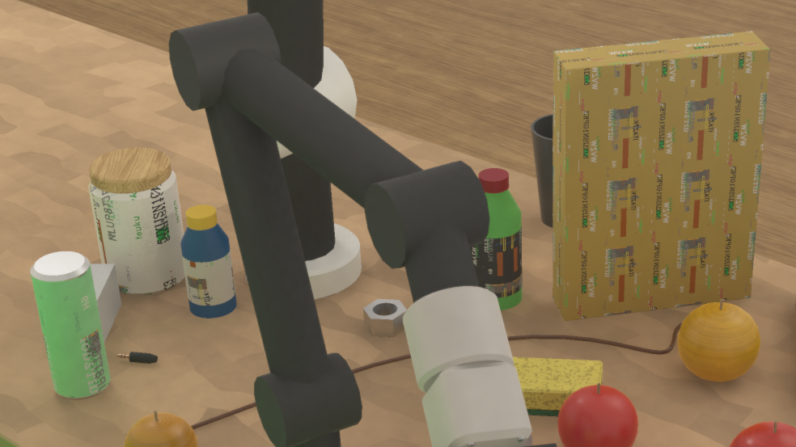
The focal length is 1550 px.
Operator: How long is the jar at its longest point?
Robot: Approx. 0.15 meters.
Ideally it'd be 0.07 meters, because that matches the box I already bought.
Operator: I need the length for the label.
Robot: Approx. 0.15 meters.
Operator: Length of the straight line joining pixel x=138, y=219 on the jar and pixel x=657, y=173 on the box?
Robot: Approx. 0.52 meters.
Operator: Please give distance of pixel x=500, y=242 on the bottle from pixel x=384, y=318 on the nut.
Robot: Approx. 0.14 meters.
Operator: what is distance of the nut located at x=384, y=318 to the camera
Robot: Approx. 1.52 meters.
